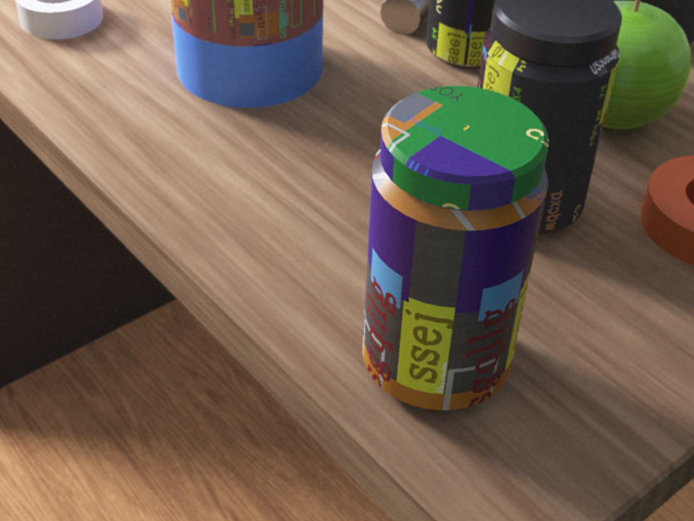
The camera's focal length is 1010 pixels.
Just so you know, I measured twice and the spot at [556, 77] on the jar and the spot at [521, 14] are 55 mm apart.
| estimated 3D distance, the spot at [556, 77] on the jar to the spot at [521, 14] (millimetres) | 55 |
